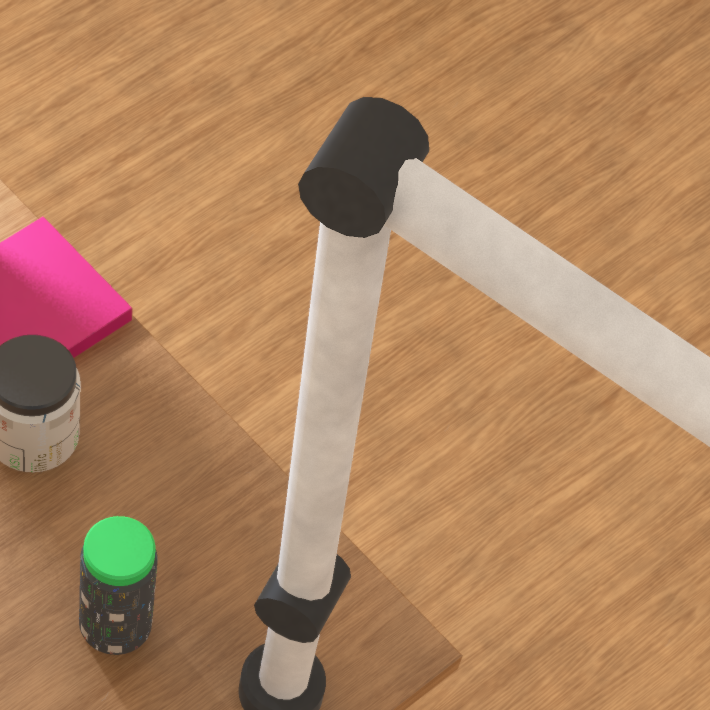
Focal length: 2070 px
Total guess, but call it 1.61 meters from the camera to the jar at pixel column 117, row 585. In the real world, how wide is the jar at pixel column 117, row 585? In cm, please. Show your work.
Depth: about 165.3 cm
Edges: (80, 584), (154, 586)
Size in pixels = sqrt((154 - 80)^2 + (586 - 584)^2) = 74 px
Physical size = depth * size in pixels / focal length = 165.3 * 74 / 2070 = 5.9 cm
